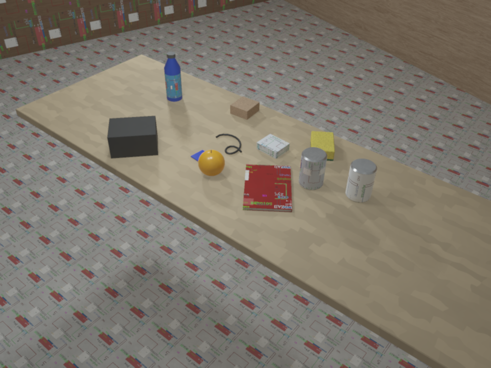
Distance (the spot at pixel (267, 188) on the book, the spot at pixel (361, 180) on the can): 27 cm
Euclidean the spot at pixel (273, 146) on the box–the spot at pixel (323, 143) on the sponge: 16 cm
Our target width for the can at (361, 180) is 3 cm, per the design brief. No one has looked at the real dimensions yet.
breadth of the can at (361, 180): 7 cm
